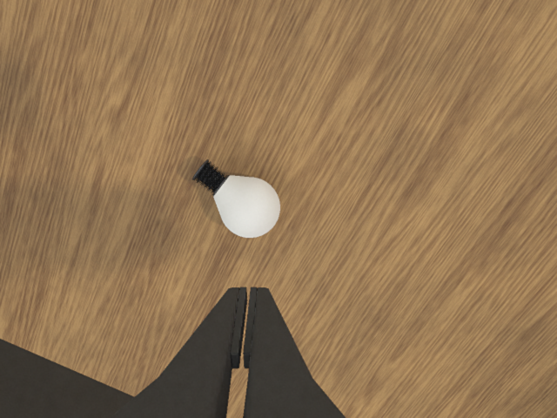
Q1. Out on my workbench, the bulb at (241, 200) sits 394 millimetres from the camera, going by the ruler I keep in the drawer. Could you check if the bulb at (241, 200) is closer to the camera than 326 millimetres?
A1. no

